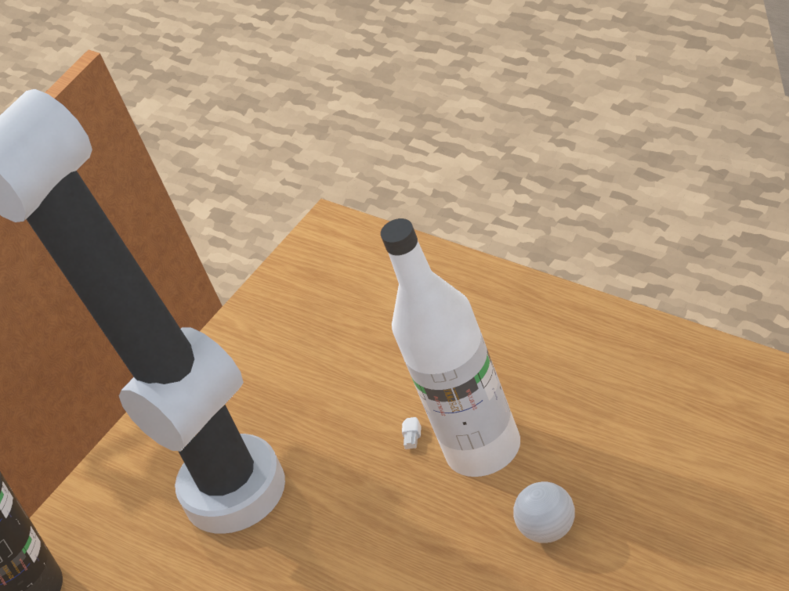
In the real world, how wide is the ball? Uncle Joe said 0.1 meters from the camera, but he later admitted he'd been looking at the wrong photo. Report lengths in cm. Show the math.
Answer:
Distance from the camera ≈ 218.8 cm
Endpoints: (513, 512), (573, 512)
Span in the image = 573 - 513 = 60 px
Focal length ≈ 2380 px
Actual span = distance from the camera · span in the image / focal length = 218.8 · 60 / 2380 = 5.5 cm
